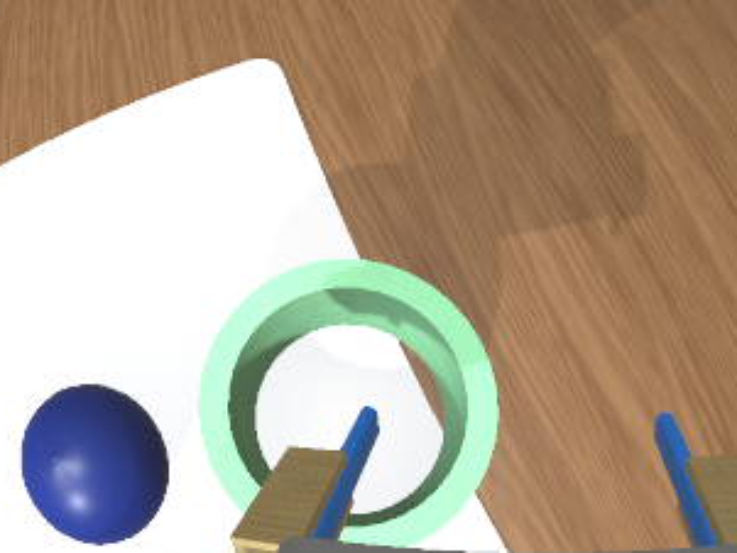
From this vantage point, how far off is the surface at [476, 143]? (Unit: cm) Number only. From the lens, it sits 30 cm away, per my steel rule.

30

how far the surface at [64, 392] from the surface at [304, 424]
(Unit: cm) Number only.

10.7

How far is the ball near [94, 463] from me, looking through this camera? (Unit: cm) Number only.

17.6

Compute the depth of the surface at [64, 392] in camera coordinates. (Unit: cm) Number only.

19.5

